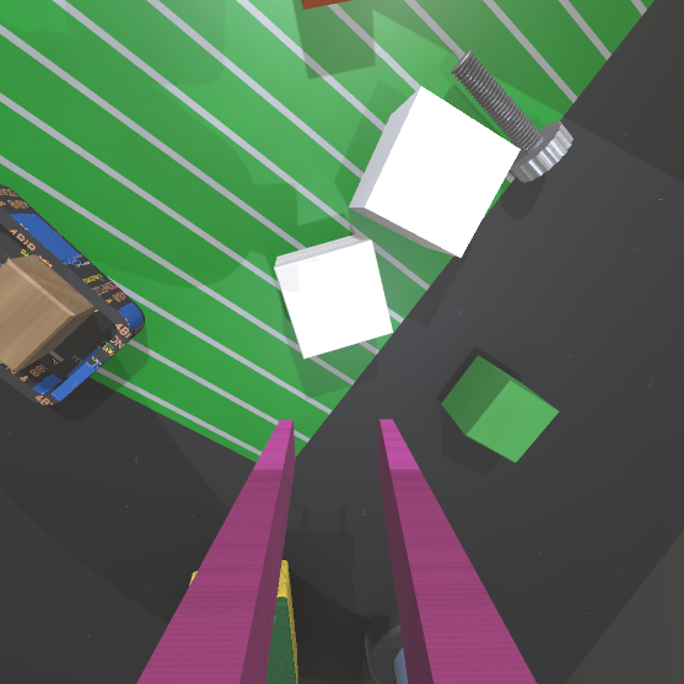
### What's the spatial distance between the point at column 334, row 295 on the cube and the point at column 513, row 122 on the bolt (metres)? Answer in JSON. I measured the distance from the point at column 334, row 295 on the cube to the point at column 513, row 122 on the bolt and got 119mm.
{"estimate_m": 0.119}

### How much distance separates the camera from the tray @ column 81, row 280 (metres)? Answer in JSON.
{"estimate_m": 0.178}

